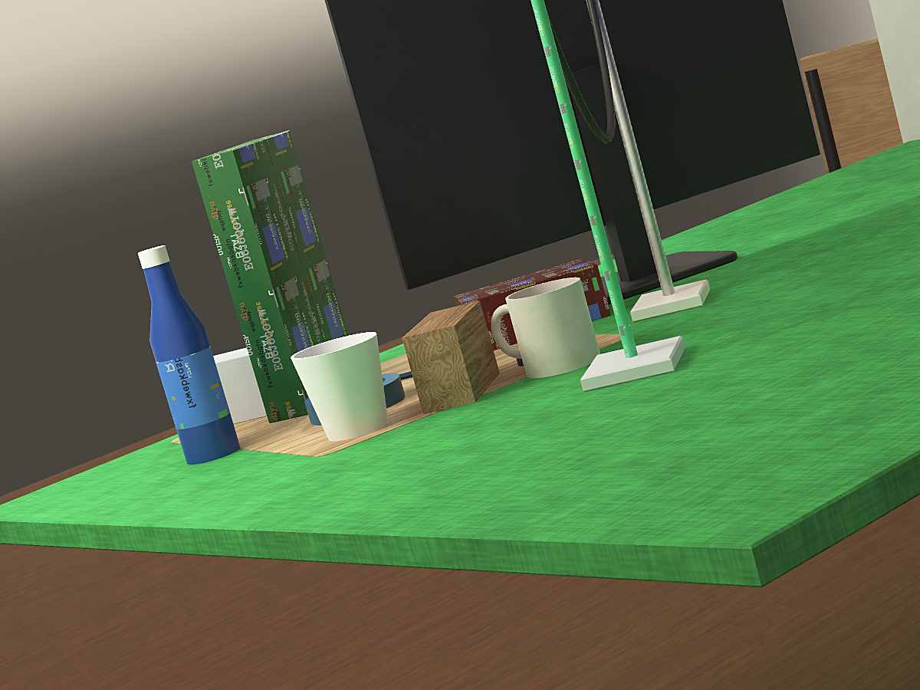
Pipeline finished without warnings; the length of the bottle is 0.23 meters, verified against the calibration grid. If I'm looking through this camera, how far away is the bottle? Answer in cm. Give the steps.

Actual size ≈ 23.0 cm (as stated)
Endpoints: (151, 248), (214, 459)
Size in pixels = sqrt((214 - 151)^2 + (459 - 248)^2) = 220 px
Focal length ≈ 1980 px
Depth = focal length * actual size / size in pixels = 1980 * 23.0 / 220 = 207.0 cm
